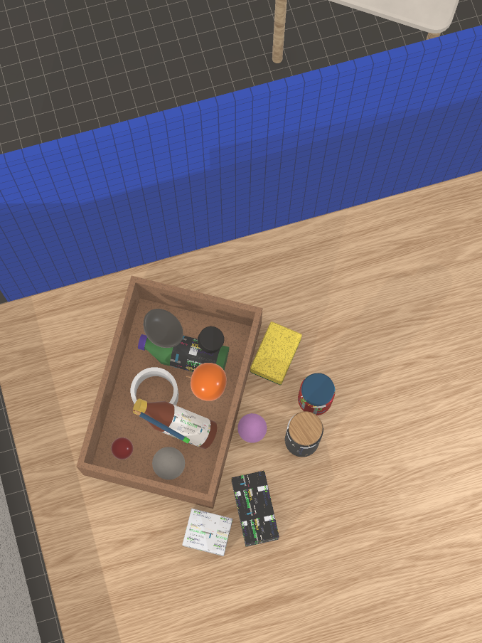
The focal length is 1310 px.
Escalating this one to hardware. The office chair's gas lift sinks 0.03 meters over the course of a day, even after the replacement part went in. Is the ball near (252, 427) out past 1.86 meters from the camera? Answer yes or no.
Yes

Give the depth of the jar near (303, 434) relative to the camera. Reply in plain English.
Roughly 2.42 meters.

